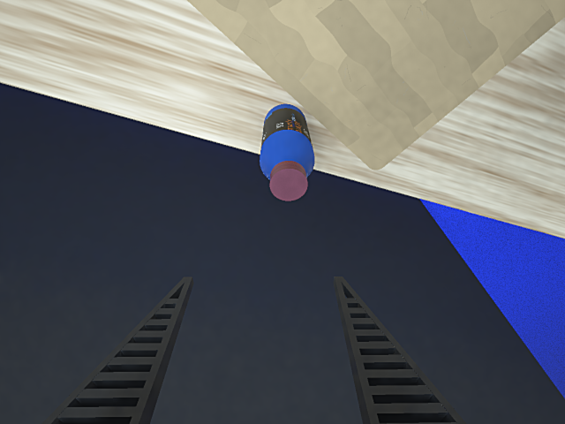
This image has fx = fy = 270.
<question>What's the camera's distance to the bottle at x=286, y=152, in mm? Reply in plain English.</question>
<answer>The camera is 220 millimeters from the bottle at x=286, y=152.</answer>
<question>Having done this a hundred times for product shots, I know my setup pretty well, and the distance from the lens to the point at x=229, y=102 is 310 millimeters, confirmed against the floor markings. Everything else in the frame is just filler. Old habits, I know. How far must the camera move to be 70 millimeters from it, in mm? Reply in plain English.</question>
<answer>Going by the figure you gave, it's 240 millimeters.</answer>
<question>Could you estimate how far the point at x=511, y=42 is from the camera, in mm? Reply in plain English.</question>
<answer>Depth: 277 millimeters.</answer>
